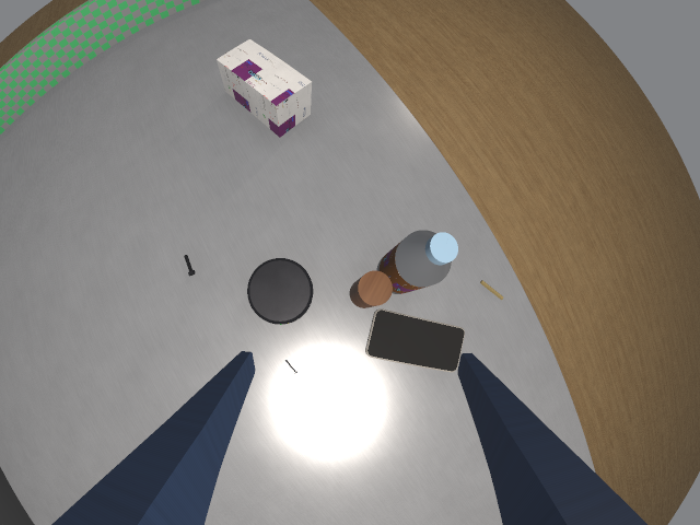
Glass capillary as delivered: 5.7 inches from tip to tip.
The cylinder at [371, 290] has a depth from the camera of 14.2 inches.
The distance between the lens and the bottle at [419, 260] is 12.3 inches.
